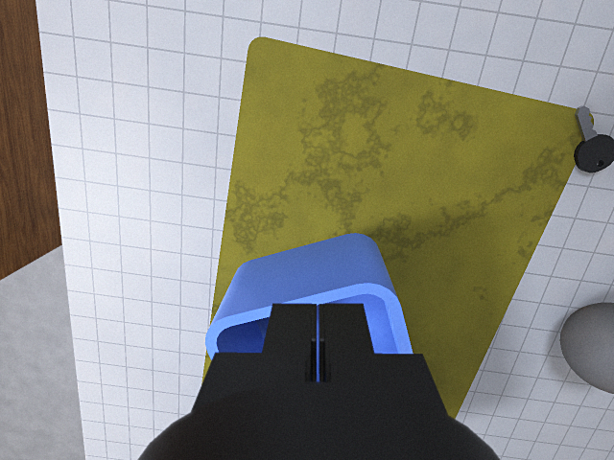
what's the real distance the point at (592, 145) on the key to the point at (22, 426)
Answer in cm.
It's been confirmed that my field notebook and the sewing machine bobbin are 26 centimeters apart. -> 206.5 centimeters
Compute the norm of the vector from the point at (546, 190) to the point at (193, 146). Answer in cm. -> 22.3 centimeters
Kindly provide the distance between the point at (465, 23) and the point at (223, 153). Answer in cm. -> 15.6 centimeters
